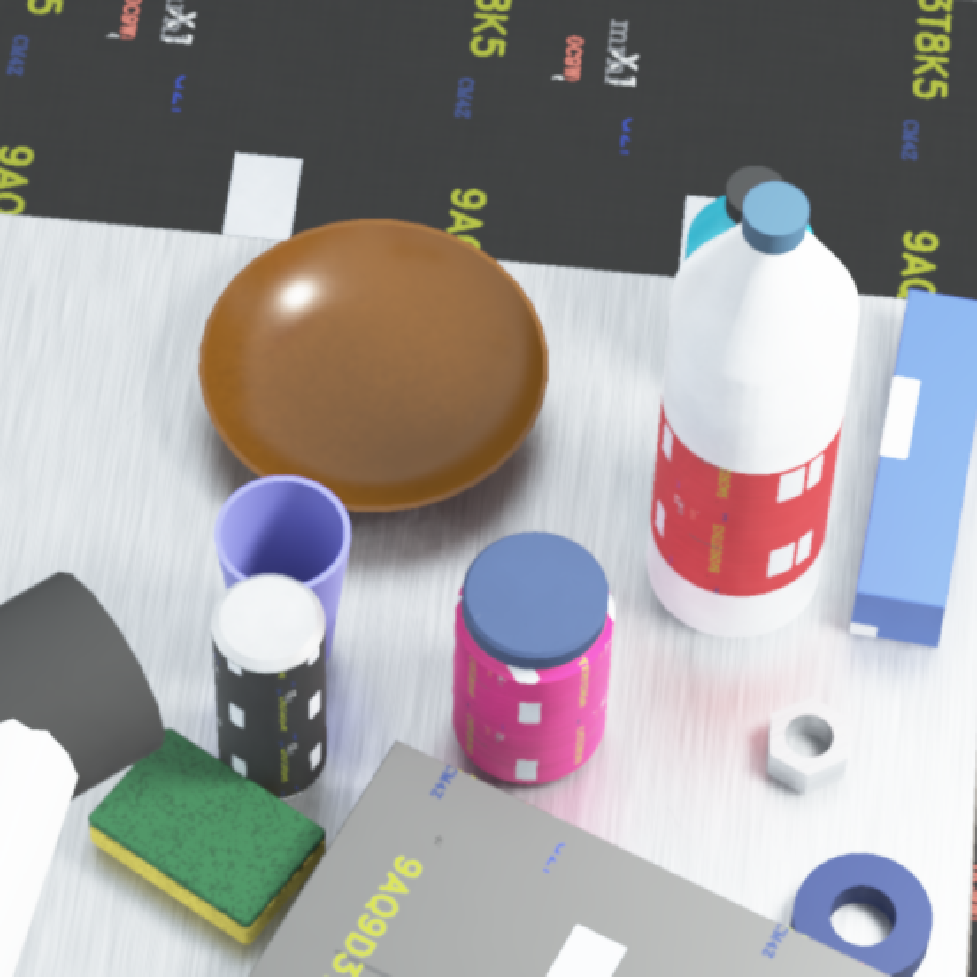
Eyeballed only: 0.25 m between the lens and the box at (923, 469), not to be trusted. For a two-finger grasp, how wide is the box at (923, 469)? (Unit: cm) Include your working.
Depth ≈ 241.5 cm
Edge pixels: (881, 461), (966, 475)
Size in the image = √((966 - 881)² + (475 - 461)²) = 86 px
Focal length ≈ 4790 px
Real size = depth × size in the image / focal length = 241.5 × 86 / 4790 = 4.3 cm
